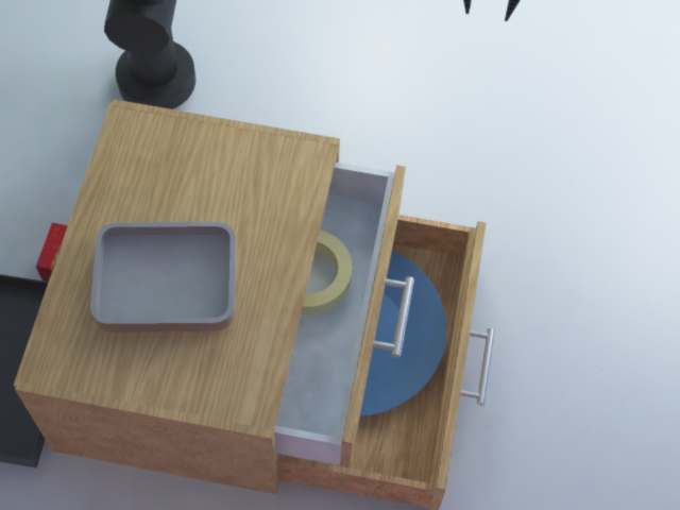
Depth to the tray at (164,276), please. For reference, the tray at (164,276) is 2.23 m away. 2.23 m
